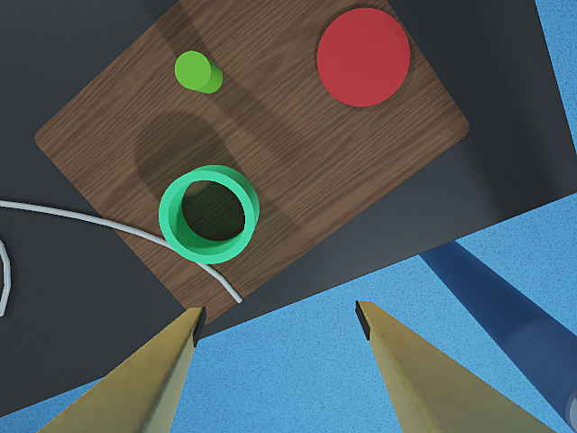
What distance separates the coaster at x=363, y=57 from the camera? Roughly 39.7 centimeters.
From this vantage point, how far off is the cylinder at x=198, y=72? Estimated at 35.4 centimeters.
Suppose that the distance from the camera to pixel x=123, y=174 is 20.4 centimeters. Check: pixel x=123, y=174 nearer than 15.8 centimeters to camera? no
